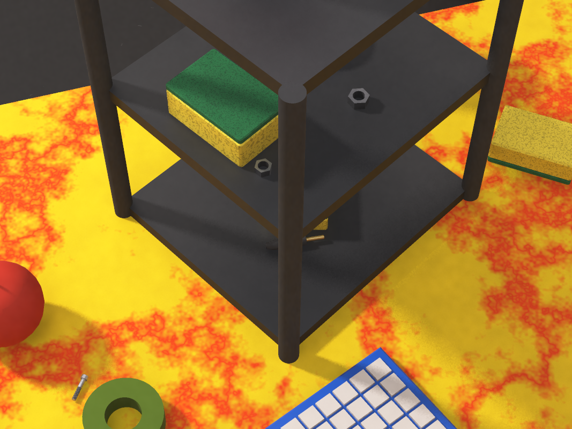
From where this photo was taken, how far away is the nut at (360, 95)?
About 99.8 cm from the camera.

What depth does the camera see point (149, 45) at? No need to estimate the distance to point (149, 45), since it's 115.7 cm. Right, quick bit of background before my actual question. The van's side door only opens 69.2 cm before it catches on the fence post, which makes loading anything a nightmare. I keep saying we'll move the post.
That's given as 115.7 cm.

